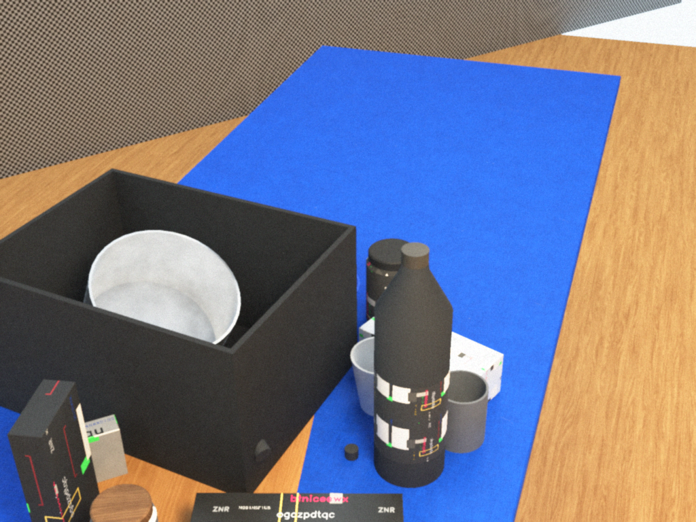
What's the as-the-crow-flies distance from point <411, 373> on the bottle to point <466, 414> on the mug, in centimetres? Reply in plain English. Around 14.7 cm, point to point.
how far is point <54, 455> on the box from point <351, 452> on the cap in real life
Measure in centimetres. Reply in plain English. Looks like 36.2 cm.
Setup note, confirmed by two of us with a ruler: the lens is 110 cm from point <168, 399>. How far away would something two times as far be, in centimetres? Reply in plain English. That would be 220 cm.
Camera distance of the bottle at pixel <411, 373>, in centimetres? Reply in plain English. 104.7 cm.
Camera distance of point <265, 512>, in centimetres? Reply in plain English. It's 102.7 cm away.
